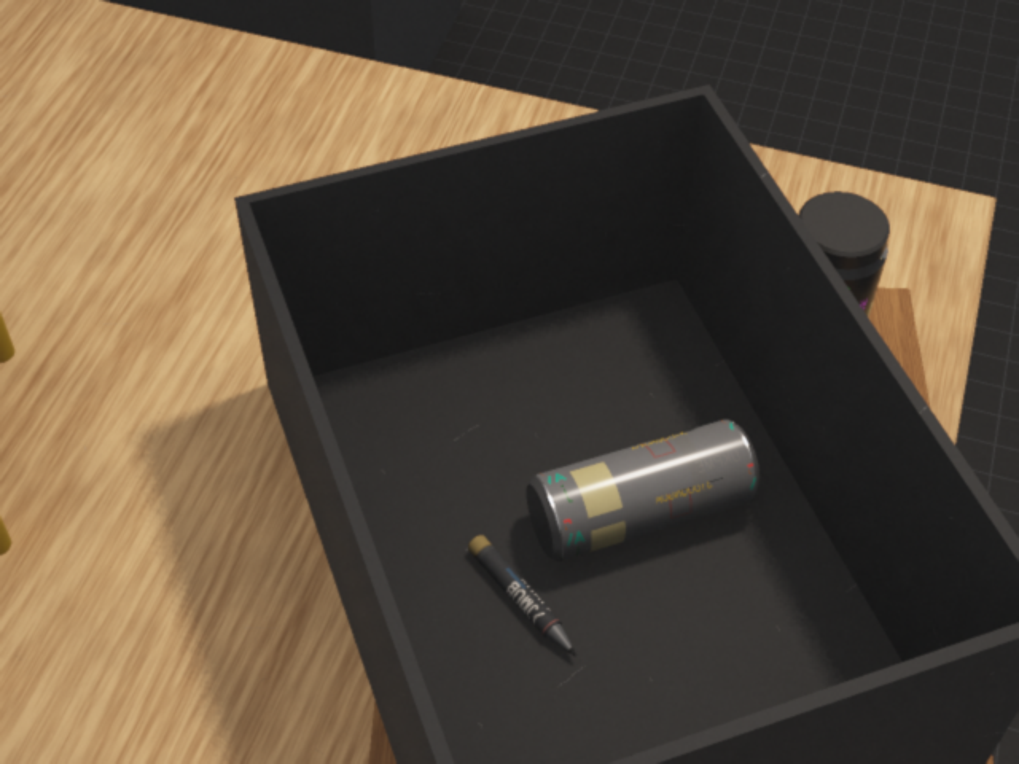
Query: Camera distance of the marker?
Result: Along the camera's viewing axis, the marker is 88.1 cm out.
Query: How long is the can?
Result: The span of the can along its longest direction is 14 cm.
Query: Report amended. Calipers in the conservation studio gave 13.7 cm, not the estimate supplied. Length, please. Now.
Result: The overall length of the can works out to 13.7 cm.
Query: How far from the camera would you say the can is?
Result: The range from the camera to the can is 86.7 cm.
